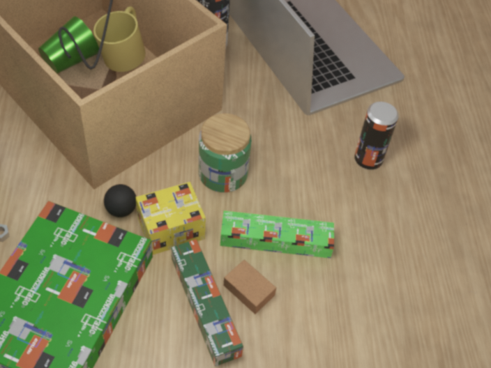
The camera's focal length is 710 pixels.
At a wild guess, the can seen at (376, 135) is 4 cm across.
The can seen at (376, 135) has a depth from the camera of 122 cm.
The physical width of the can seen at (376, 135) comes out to 5 cm.
